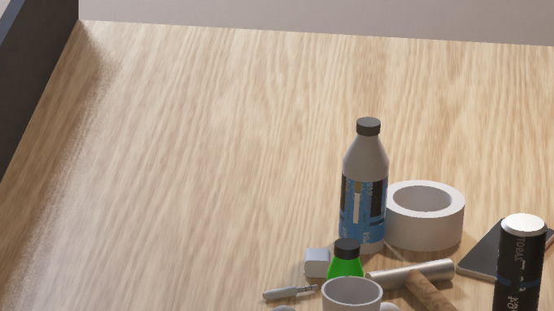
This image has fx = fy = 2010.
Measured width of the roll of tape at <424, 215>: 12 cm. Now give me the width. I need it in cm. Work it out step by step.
True size = 12.0 cm (as stated)
Answer: 12.0 cm
